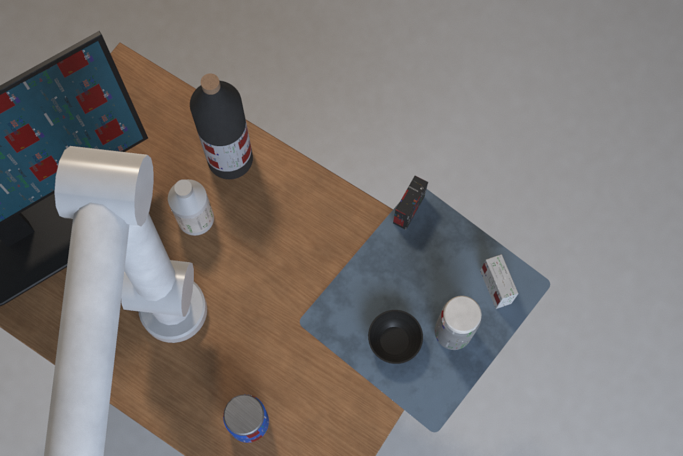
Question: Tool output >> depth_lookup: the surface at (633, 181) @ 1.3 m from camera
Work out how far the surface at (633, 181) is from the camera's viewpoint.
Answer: 1.3 m

